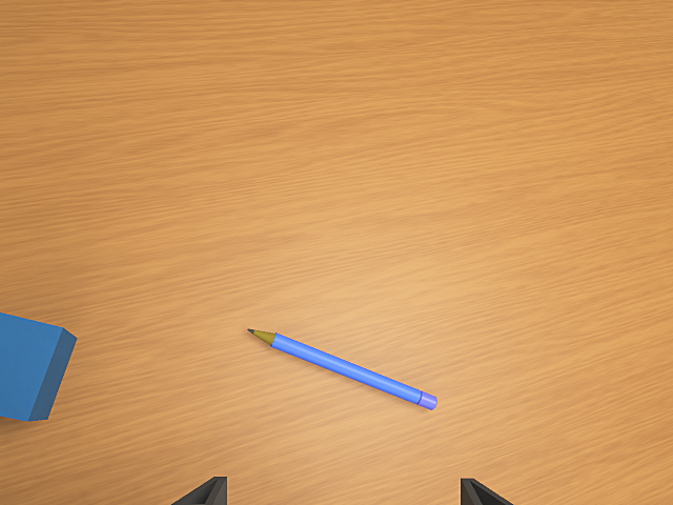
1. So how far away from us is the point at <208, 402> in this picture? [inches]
10.3 inches
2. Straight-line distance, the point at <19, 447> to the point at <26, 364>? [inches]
1.9 inches
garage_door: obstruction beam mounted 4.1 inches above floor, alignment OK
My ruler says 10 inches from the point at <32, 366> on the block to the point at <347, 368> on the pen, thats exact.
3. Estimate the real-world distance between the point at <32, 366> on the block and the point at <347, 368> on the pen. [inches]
10 inches
